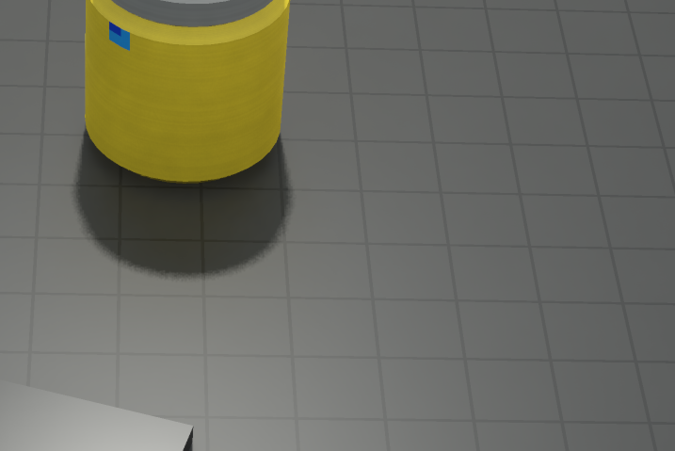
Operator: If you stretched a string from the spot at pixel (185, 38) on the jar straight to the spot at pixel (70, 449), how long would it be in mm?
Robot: ~184mm
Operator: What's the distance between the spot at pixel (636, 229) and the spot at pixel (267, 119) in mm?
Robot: ~165mm
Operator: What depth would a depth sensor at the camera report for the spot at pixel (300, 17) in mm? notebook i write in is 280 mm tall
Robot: ~1101mm
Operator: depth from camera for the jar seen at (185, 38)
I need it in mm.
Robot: ~947mm
